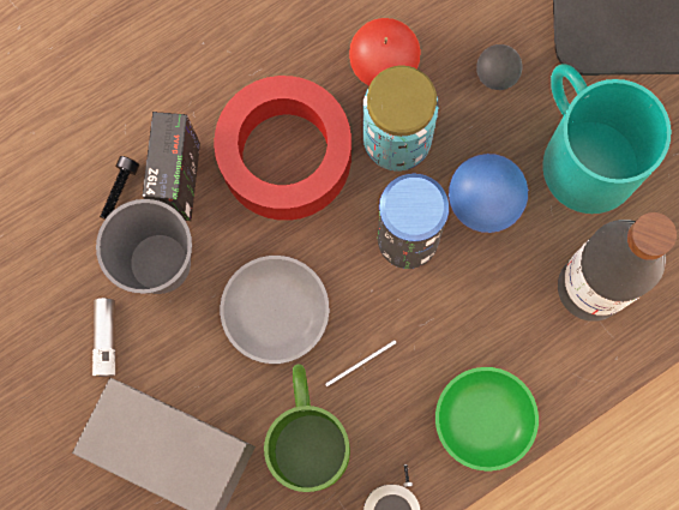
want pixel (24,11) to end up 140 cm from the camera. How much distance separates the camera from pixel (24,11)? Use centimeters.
I'd estimate 112.7 cm.
